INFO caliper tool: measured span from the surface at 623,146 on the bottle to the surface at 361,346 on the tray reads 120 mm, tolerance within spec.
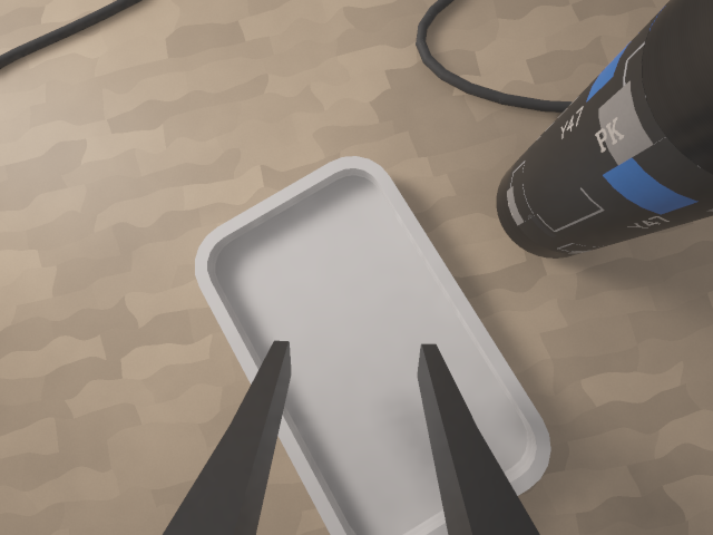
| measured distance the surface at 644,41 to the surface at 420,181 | 104 mm. |
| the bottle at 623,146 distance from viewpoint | 92 mm. |
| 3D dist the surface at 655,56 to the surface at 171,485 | 223 mm. |
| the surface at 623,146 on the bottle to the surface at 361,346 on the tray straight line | 120 mm. |
